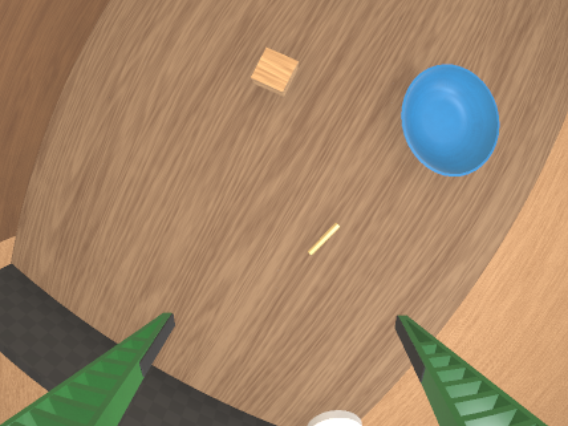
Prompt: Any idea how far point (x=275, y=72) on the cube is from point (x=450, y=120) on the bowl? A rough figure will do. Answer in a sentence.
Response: A straight line from point (x=275, y=72) on the cube to point (x=450, y=120) on the bowl would be 21 cm long.

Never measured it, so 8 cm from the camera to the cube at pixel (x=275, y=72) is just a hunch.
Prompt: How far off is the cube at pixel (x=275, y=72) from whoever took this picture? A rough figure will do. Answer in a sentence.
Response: Seen from the camera, the cube at pixel (x=275, y=72) lies at a depth of 32 cm.

